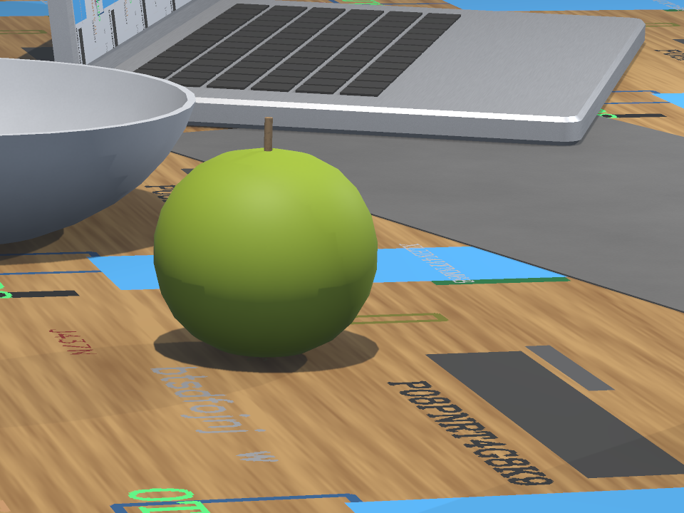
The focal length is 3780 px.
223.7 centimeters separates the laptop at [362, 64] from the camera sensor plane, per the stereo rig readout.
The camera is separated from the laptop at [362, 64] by 223.7 centimeters.
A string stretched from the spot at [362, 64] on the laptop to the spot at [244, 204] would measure 73.5 centimeters.
